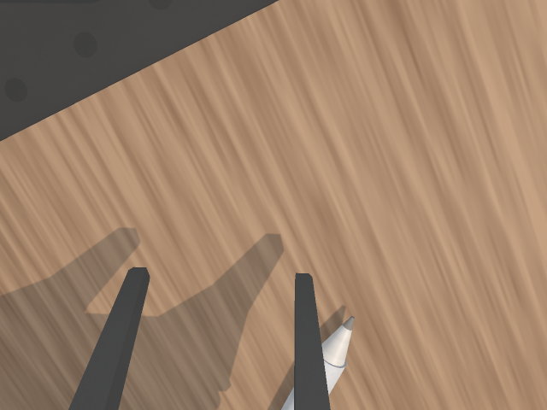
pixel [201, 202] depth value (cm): 15
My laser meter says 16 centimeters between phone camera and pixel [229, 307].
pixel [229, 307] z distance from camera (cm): 16
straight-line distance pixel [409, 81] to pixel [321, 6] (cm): 4
